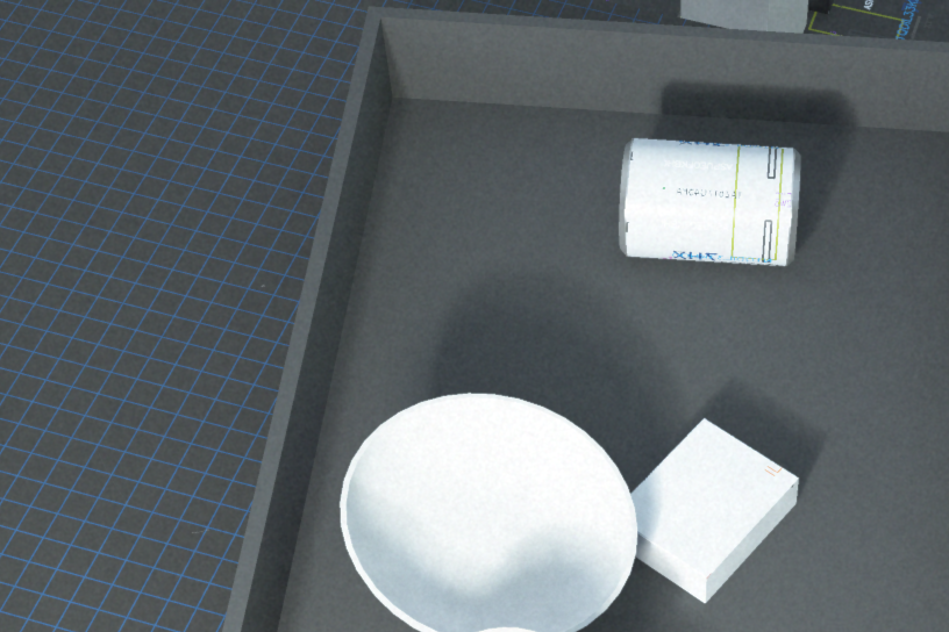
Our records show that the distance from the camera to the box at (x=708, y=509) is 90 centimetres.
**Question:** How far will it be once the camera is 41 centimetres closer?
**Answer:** 49 centimetres

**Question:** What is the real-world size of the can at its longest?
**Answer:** 8.5 centimetres

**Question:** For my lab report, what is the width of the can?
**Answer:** 5.7 centimetres

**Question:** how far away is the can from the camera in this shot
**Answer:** 96.8 centimetres

